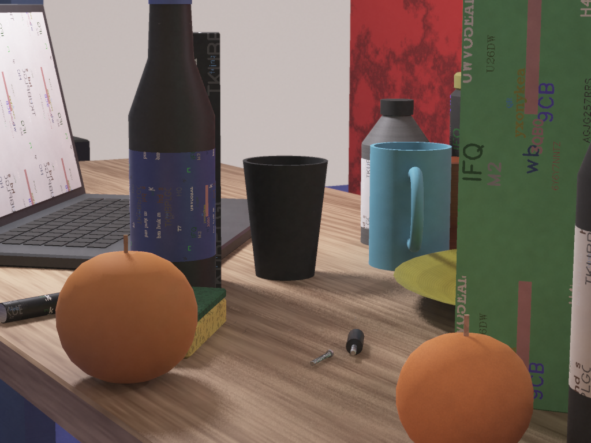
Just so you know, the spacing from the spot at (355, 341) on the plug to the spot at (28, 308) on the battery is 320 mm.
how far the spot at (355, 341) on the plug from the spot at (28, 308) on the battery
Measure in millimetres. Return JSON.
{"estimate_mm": 320}

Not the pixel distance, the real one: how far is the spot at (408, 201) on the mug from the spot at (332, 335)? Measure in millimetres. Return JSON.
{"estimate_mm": 307}

